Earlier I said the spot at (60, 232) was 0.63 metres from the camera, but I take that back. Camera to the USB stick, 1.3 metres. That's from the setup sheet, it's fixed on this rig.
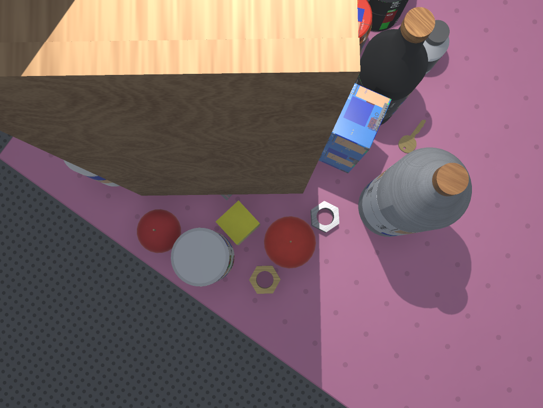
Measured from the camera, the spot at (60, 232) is 1.64 metres away.
